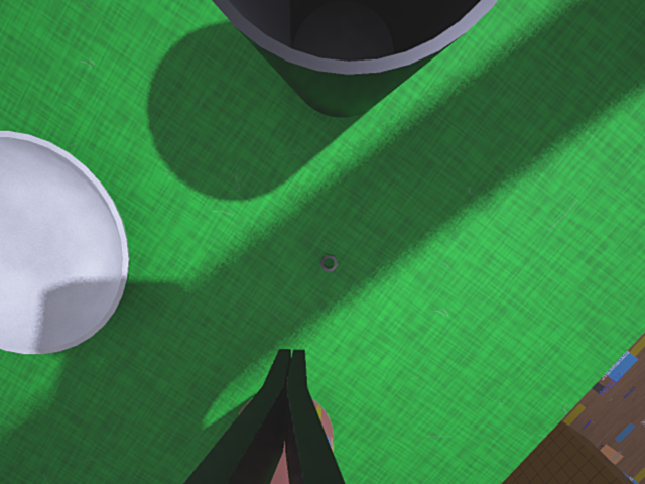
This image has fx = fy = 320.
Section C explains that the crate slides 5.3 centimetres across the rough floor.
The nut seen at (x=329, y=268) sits 19 centimetres from the camera.
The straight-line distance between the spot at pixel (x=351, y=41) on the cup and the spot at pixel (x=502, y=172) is 11 centimetres.
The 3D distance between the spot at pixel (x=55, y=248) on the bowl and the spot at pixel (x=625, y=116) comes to 34 centimetres.
